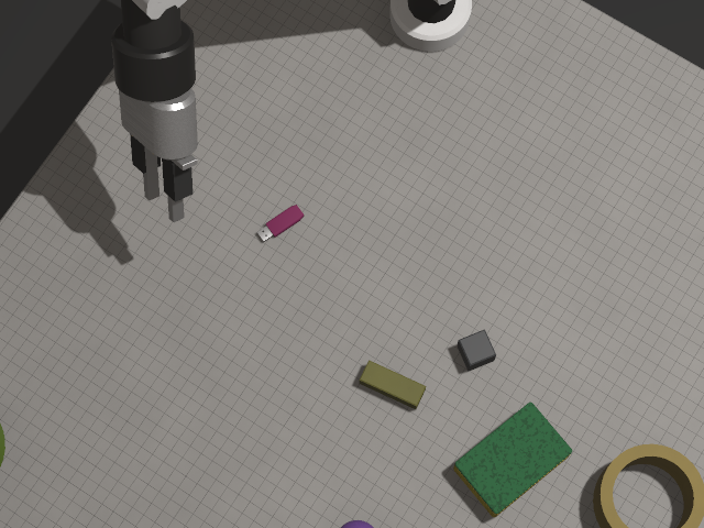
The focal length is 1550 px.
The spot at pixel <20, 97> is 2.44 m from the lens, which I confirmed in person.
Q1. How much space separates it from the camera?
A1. The depth is 2.44 m.

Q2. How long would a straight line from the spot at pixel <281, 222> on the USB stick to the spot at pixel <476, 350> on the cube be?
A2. 0.24 m

